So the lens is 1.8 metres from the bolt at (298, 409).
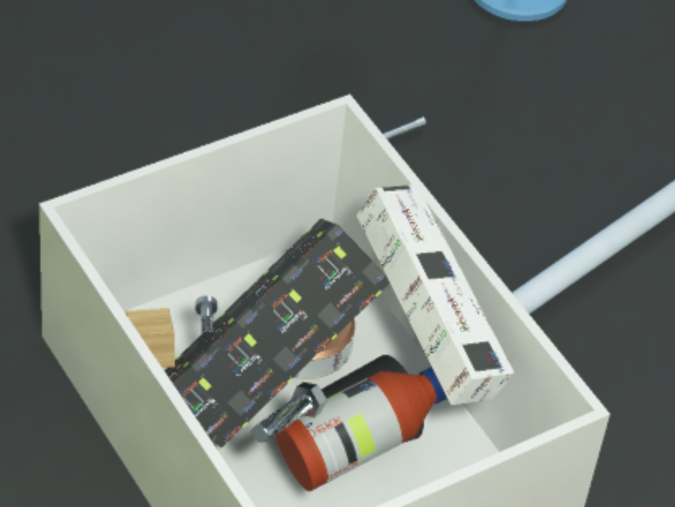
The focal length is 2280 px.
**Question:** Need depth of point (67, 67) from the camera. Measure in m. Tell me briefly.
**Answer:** 2.2 metres from the camera.

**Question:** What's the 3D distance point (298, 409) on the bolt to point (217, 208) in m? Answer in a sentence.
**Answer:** I get 0.3 metres.

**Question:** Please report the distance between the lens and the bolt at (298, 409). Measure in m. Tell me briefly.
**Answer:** According to the information above, 1.8 metres.

